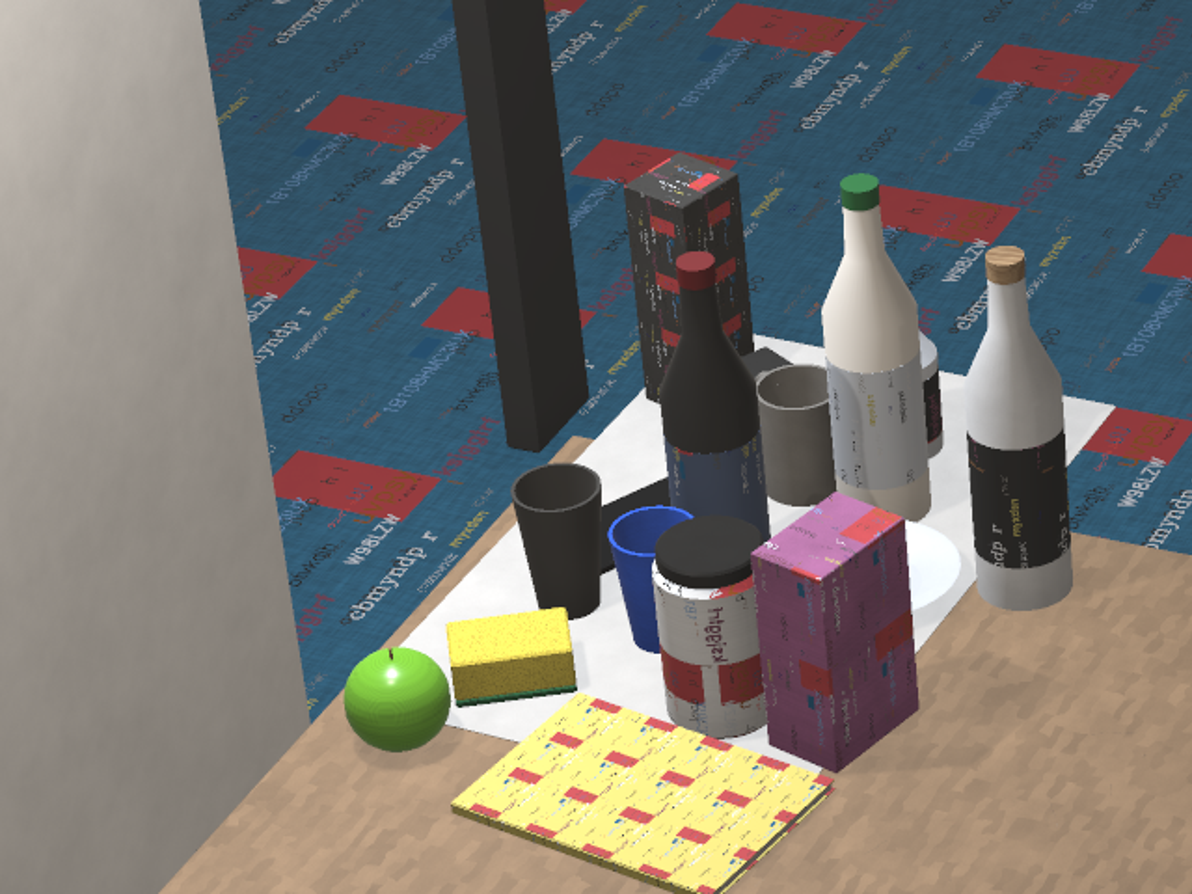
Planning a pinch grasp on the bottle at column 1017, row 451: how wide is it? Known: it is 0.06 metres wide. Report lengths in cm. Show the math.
Actual size = 6.0 cm (as stated)
There's nothing to calculate: the width is 6.0 cm.
